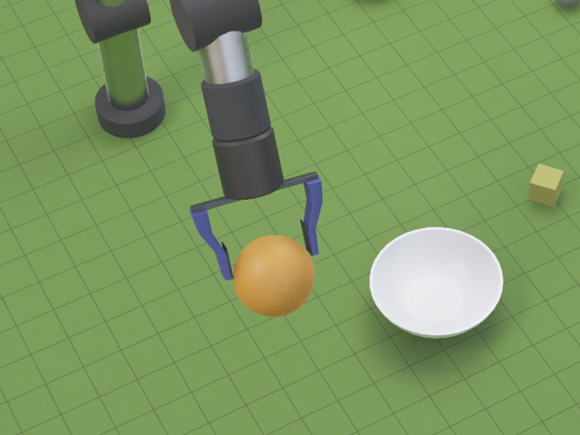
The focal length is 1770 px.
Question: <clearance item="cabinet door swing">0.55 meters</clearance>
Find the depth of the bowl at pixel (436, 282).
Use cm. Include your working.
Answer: True size: about 15.3 cm
Endpoints: (370, 282), (502, 282)
Size in the image = 502 - 370 = 132 px
Depth = focal length * true size / size in the image = 1770 * 15.3 / 132 = 205.2 cm
